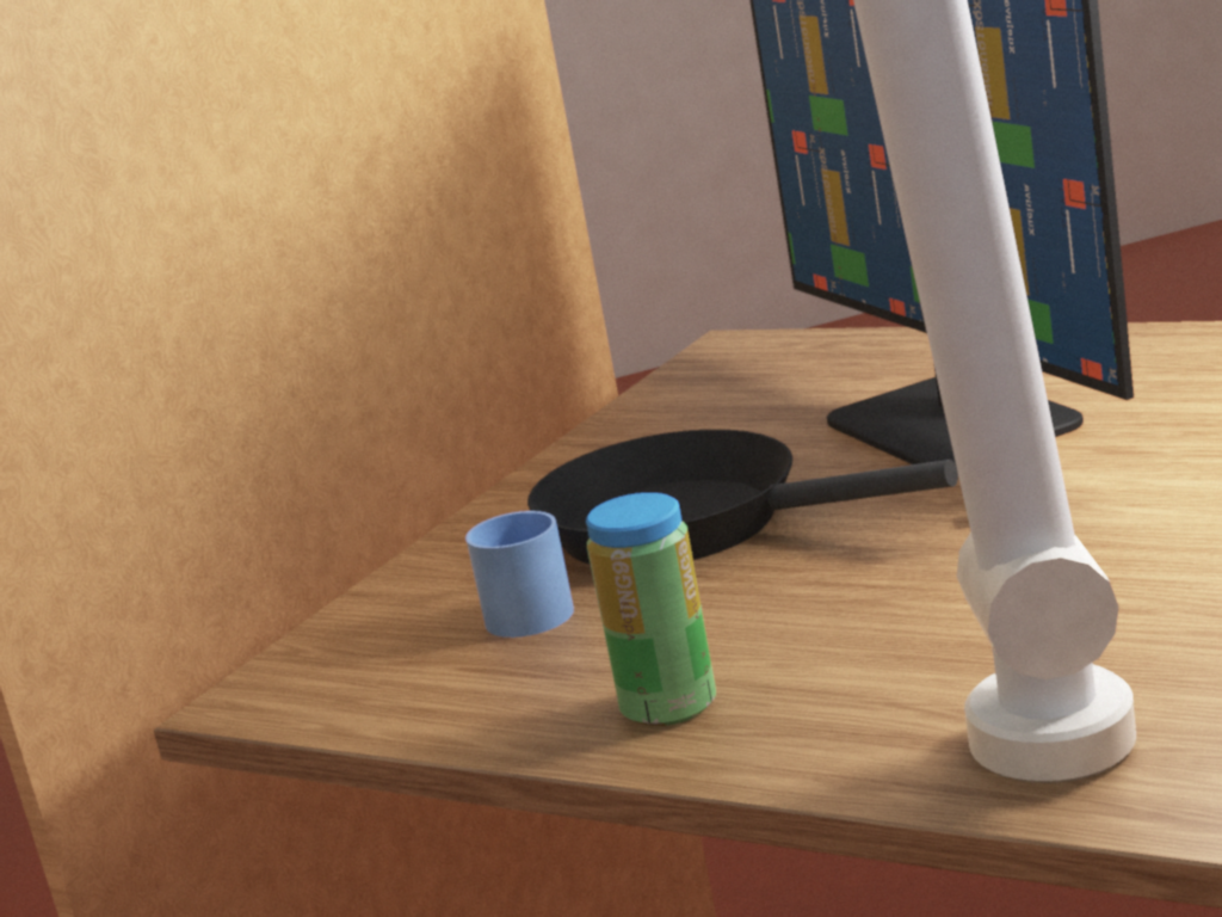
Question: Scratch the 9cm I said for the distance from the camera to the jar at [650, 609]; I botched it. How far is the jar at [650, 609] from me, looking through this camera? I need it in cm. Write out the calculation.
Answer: Real size ≈ 7.0 cm
Endpoints: (601, 618), (700, 600)
Size in the image = √((700 − 601)² + (618 − 600)²) = 101 px
Focal length ≈ 1880 px
Distance = focal length × real size / size in the image = 1880 × 7.0 / 101 = 130.3 cm
